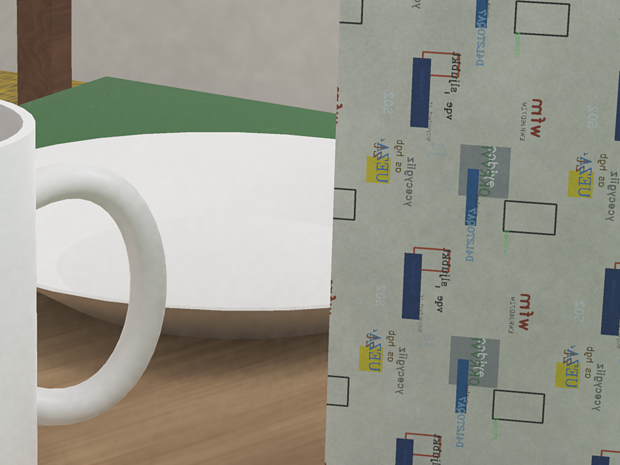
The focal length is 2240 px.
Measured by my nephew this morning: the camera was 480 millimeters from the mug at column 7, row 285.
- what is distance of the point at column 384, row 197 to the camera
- 487 millimeters.
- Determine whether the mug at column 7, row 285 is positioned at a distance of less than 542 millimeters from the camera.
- Yes.
